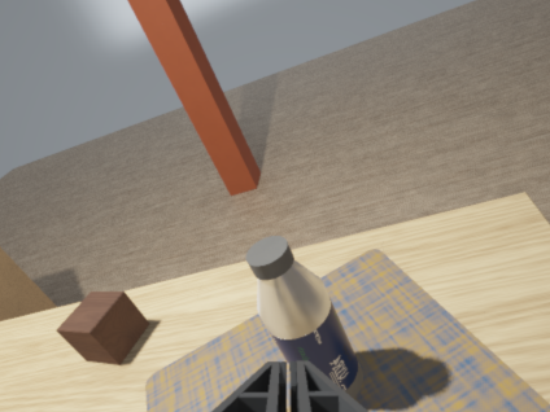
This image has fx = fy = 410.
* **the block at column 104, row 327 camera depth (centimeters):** 45.5
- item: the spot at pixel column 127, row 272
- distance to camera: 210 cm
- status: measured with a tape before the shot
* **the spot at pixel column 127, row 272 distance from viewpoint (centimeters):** 210
